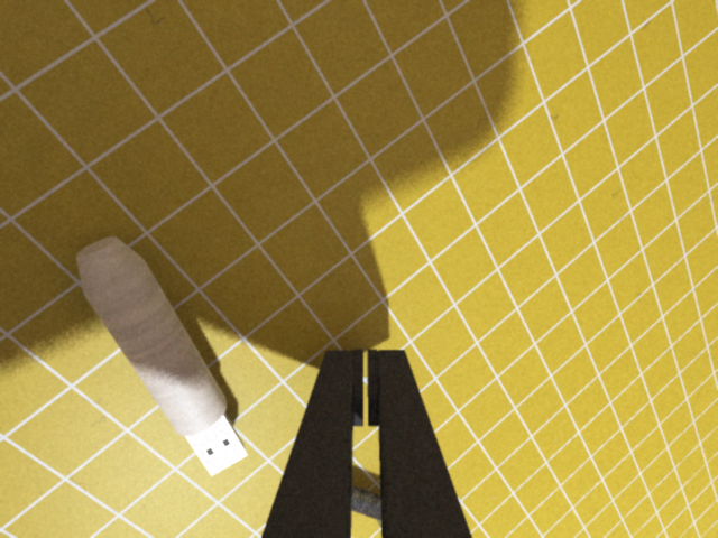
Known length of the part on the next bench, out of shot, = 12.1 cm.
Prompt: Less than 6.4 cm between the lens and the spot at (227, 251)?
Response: No.

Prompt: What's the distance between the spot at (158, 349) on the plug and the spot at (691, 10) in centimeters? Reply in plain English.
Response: Straight-line distance, the spot at (158, 349) on the plug to the spot at (691, 10): 15.2 cm.

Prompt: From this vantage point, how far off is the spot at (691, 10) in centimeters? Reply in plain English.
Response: The z-distance from the camera to the spot at (691, 10) is 12.8 cm.

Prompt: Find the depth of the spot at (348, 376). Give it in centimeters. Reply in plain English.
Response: Relative to the camera, the spot at (348, 376) sits at a depth of 10.2 cm.

